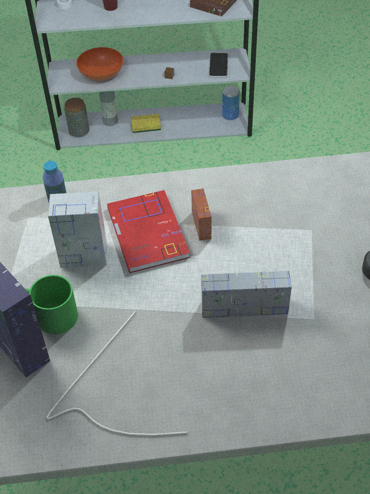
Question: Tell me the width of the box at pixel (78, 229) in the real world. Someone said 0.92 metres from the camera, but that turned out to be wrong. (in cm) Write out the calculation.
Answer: Depth ≈ 155.9 cm
Edges: (51, 231), (104, 228)
Apparent size = √((104 − 51)² + (231 − 228)²) = 53 px
Focal length ≈ 770 px
Physical size = depth × apparent size ÷ focal length = 155.9 × 53 ÷ 770 = 10.7 cm
